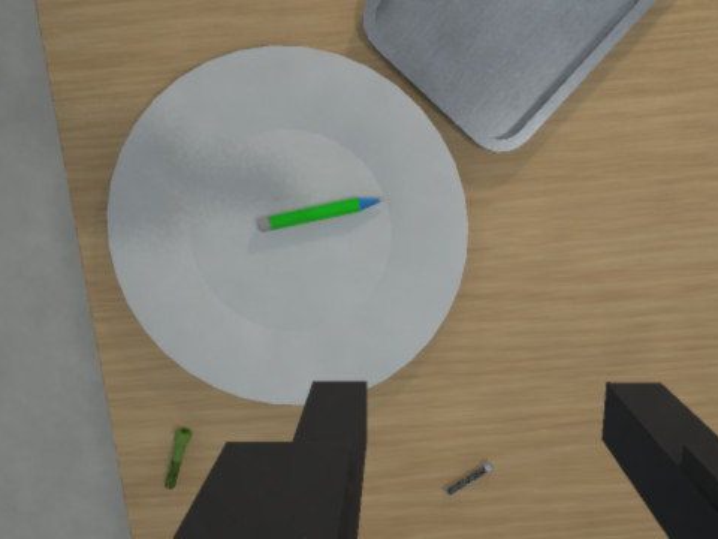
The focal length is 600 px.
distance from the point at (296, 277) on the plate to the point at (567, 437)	0.238 m
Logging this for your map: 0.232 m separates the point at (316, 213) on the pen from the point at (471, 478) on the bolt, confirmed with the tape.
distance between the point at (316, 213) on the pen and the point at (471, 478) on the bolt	0.232 m
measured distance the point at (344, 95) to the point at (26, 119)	0.92 m
